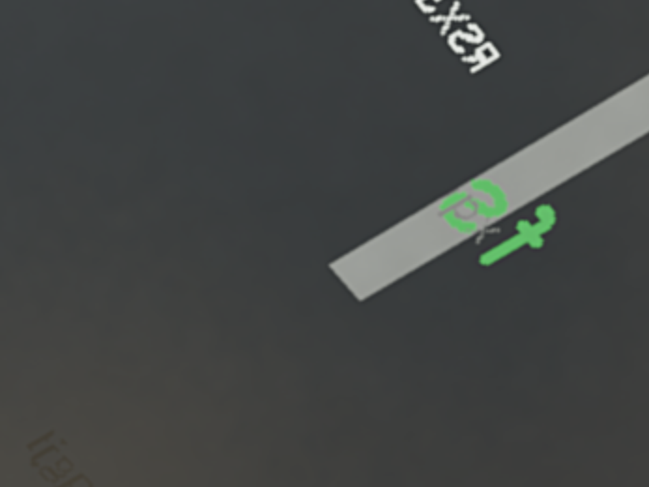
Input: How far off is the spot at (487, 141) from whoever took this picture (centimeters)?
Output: About 25.5 cm.
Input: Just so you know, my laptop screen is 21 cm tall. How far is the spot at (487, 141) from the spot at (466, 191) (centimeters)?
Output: Estimated: 0.6 cm.
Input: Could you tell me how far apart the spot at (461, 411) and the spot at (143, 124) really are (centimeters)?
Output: About 4.6 cm.
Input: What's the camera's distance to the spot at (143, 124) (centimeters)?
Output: 25.2 cm.
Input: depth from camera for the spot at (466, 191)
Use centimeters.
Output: Close to 25.8 cm.
